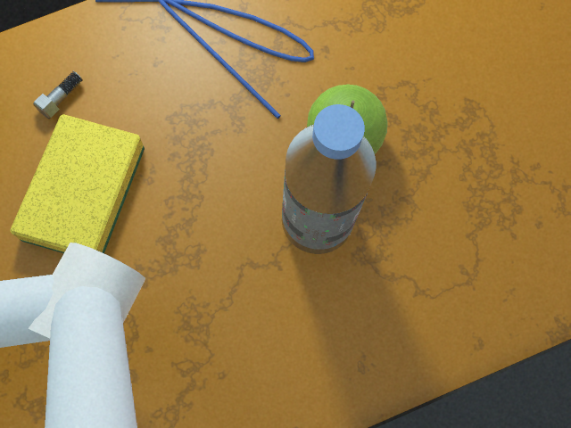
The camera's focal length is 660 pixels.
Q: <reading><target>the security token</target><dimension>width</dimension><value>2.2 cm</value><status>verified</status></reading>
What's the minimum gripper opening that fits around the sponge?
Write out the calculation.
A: Distance ≈ 54.0 cm
Endpoints: (35, 171), (122, 204)
Apparent span = √((122 − 35)² + (204 − 171)²) = 93 px
True span = distance × apparent span / focal length = 54.0 × 93 / 660 = 7.6 cm
